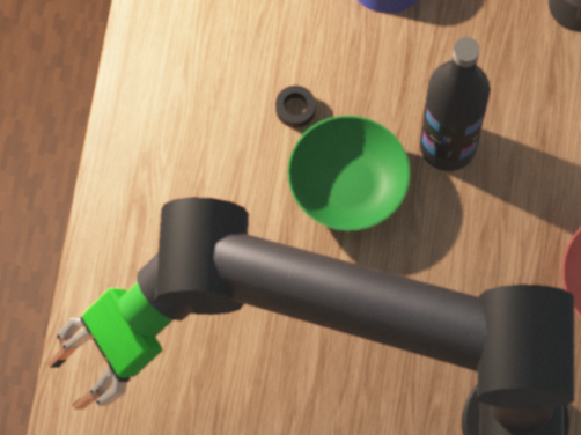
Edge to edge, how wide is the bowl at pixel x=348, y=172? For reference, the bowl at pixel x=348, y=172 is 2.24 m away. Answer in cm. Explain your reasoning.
Depth ≈ 224.0 cm (as stated)
Opposite edges: (287, 172), (409, 172)
Apparent size = 409 − 287 = 122 px
Focal length ≈ 1740 px
Physical size = depth × apparent size ÷ focal length = 224.0 × 122 ÷ 1740 = 15.7 cm
